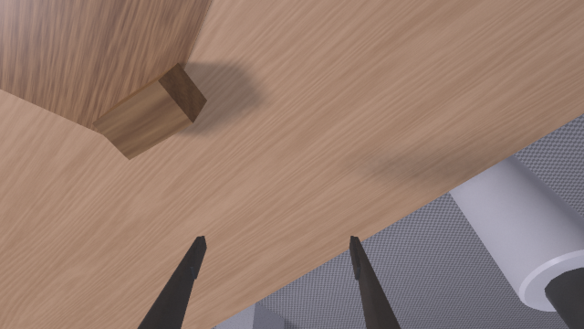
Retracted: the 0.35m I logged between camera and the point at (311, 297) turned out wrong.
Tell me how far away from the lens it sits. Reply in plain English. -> The point at (311, 297) sits about 1.635m away.
